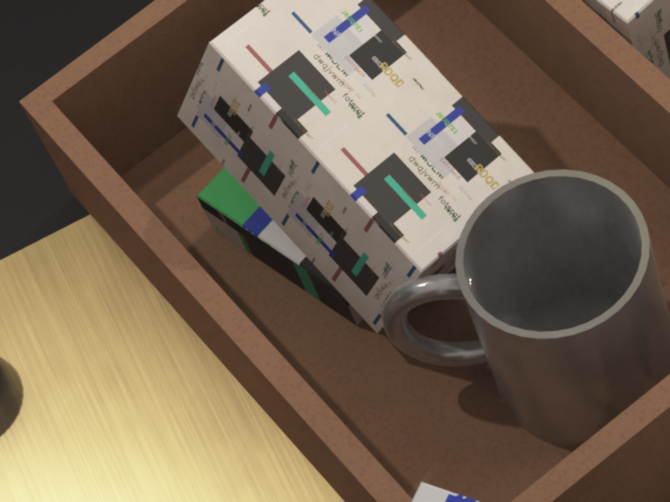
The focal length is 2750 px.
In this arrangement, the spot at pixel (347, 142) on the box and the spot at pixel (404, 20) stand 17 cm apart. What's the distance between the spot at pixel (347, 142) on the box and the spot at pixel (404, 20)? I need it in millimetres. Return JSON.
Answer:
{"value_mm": 170}
